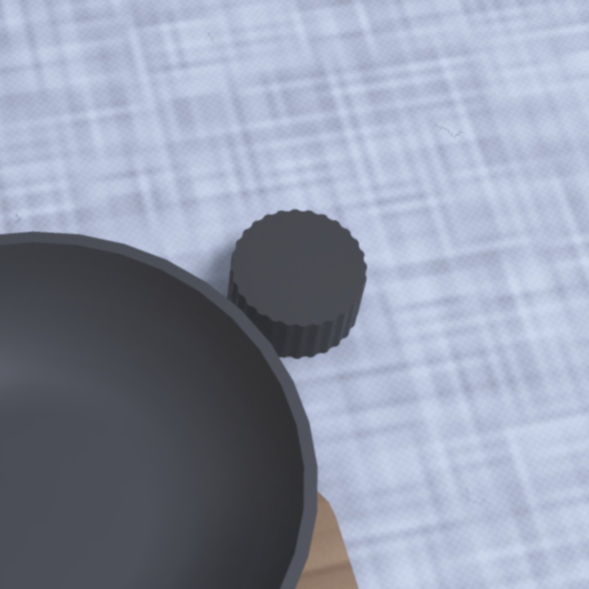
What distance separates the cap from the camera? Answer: Roughly 44.7 cm.
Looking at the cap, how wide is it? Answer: It's about 3.3 cm across.
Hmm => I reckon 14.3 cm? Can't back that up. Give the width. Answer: Approximately 3.3 cm.
